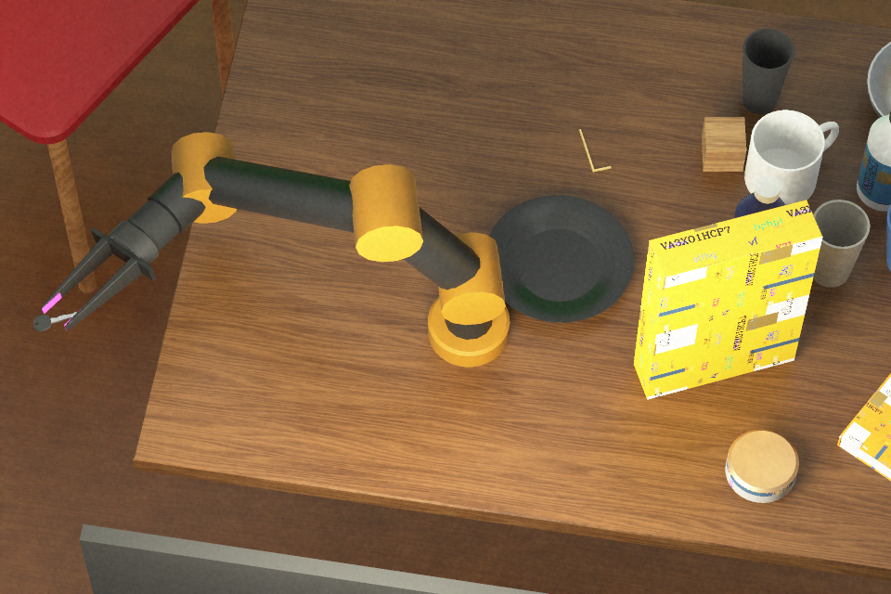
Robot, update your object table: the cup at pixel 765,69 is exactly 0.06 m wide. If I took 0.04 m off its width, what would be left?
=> 0.02 m
